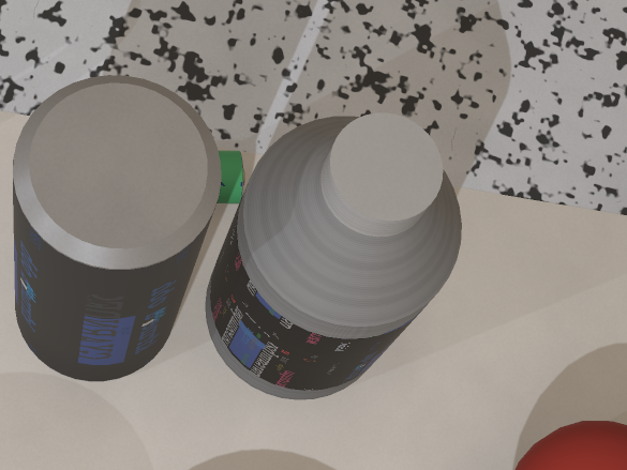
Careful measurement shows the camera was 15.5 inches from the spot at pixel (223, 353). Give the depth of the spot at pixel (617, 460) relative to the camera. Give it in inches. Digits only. 14.3
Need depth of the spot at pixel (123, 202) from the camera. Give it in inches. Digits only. 11.7
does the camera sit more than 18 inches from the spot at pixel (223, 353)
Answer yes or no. No
